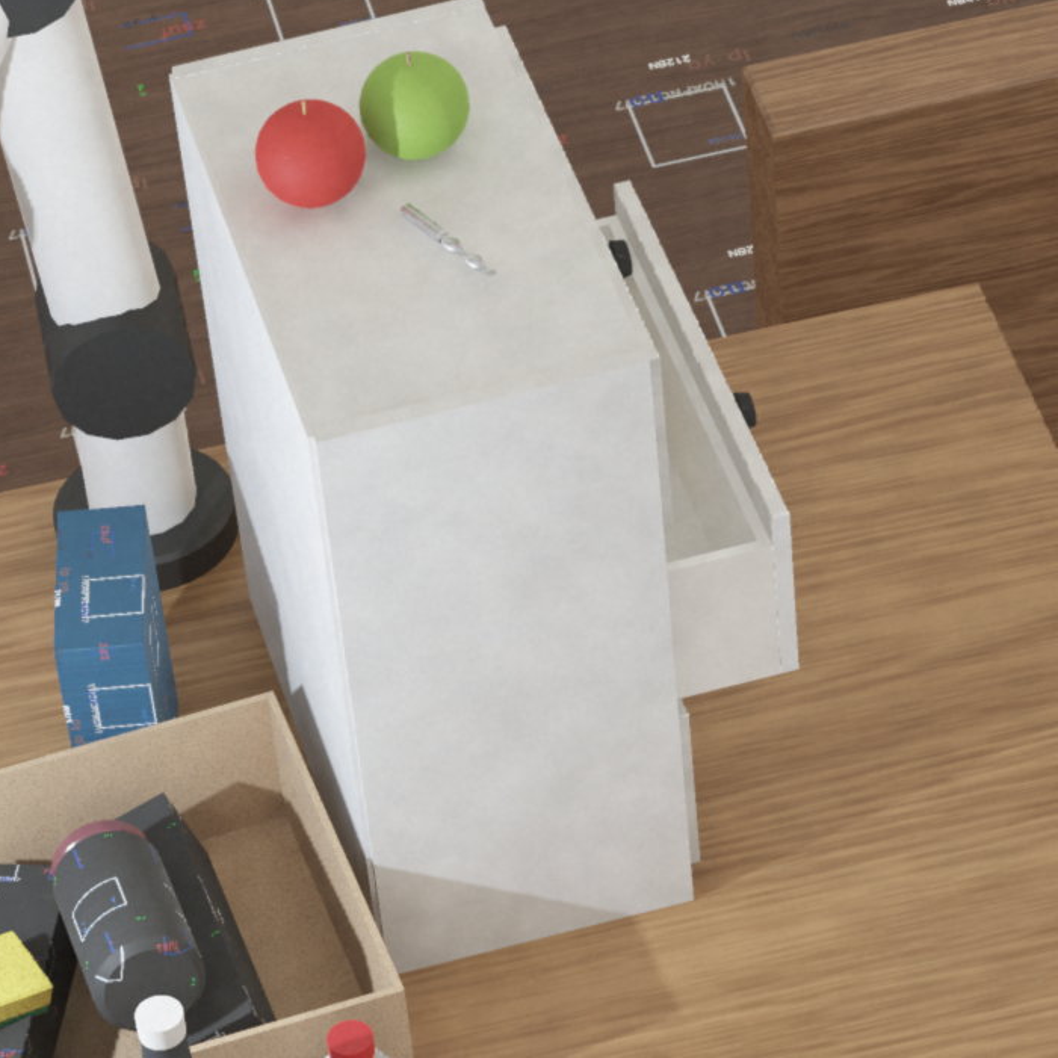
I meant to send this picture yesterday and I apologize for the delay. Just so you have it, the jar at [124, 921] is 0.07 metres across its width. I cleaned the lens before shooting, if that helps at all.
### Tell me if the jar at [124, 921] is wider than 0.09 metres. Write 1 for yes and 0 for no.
0

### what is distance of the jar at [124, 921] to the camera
Approximately 3.34 metres

